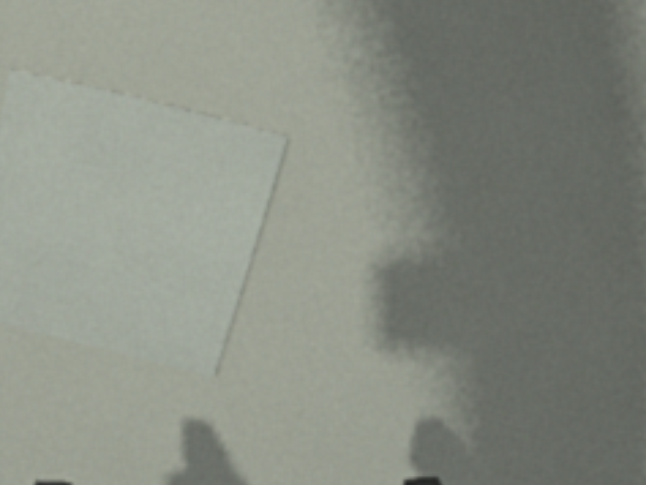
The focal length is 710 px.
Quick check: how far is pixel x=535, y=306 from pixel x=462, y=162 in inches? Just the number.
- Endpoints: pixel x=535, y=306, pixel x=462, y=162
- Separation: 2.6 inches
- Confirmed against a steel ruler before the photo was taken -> 2.6
